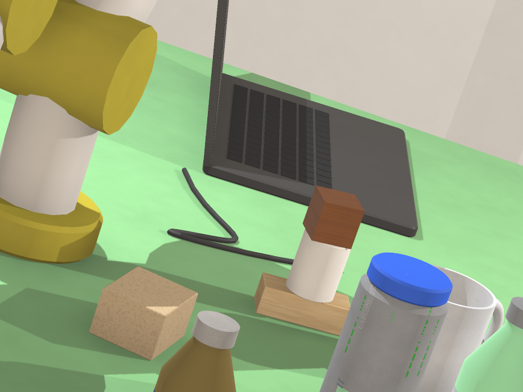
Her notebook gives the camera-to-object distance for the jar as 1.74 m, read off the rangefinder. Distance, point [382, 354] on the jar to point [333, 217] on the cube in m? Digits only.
0.23
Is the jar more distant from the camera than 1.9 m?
no
